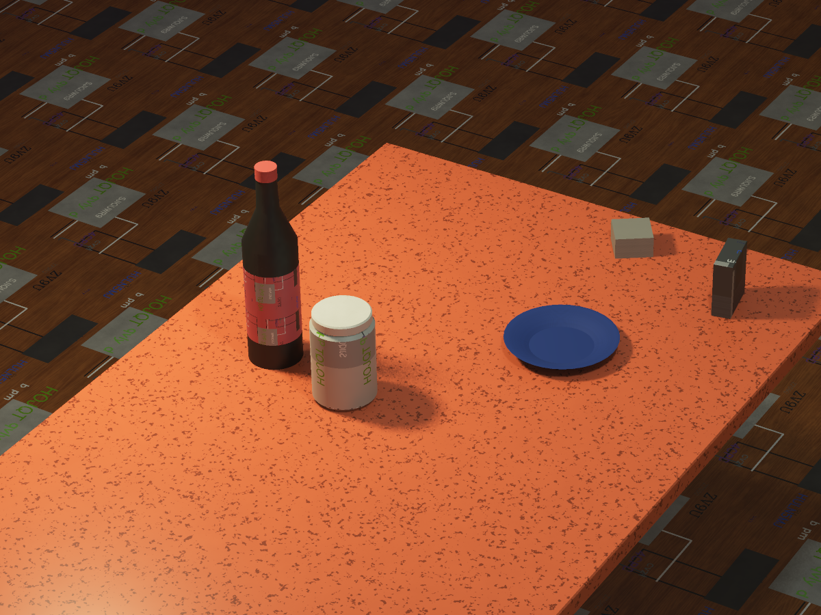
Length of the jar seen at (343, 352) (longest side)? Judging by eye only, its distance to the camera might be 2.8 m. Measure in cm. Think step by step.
Depth: about 379.3 cm
Edge pixels: (341, 295), (345, 410)
Span in the image = sqrt((345 - 341)^2 + (410 - 295)^2) = 115 px
Focal length: about 2840 px
Actual span = depth * span in the image / focal length = 379.3 * 115 / 2840 = 15.4 cm
